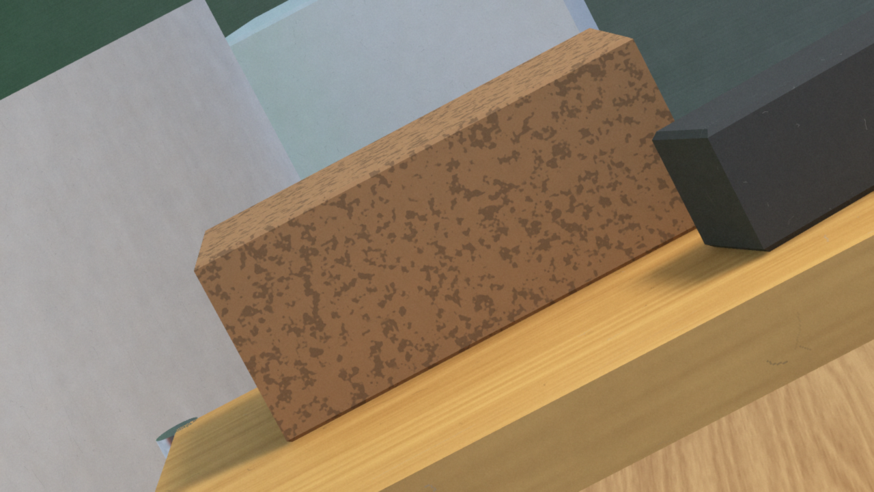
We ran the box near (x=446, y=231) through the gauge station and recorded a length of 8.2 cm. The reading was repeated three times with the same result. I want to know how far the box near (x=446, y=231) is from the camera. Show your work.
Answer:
Actual size: about 8.2 cm, as given
Endpoints: (234, 344), (670, 113)
Size in the image = sqrt((670 - 234)^2 + (344 - 113)^2) = 493 px
Focal length: about 2280 px
Depth = focal length * actual size / size in the image = 2280 * 8.2 / 493 = 37.9 cm
